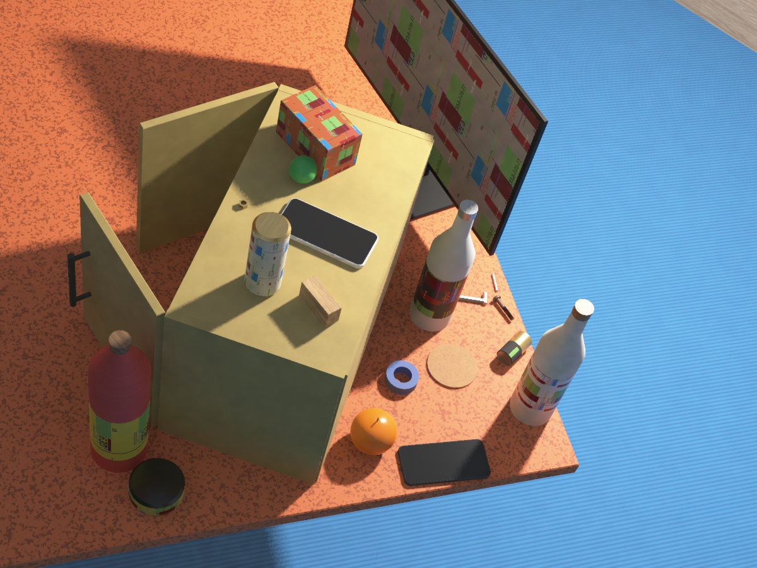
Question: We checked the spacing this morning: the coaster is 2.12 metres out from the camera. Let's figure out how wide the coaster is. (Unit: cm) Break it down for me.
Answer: Distance from the camera = 212.0 cm (your figure)
Endpoints: (427, 366), (477, 366)
Apparent size = 477 - 427 = 50 px
Focal length ~ 1220 px
Physical size = distance from the camera * apparent size / focal length = 212.0 * 50 / 1220 = 8.7 cm
